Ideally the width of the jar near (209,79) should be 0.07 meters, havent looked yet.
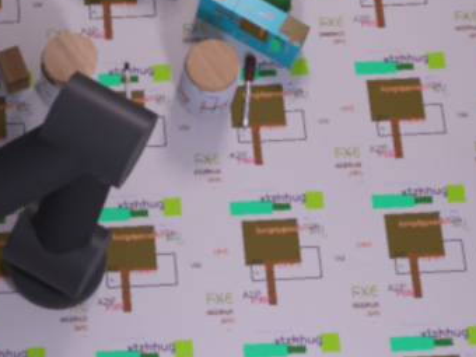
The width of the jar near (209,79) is 0.08 meters.
